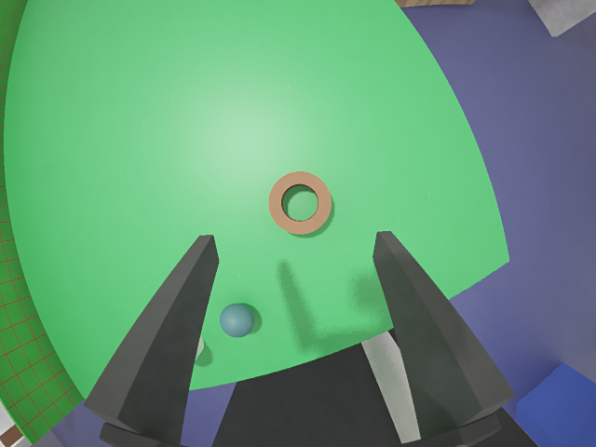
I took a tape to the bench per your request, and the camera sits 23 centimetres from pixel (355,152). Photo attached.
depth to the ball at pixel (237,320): 21 centimetres.
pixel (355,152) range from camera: 23 centimetres.
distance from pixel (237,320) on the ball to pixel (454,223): 23.1 centimetres.
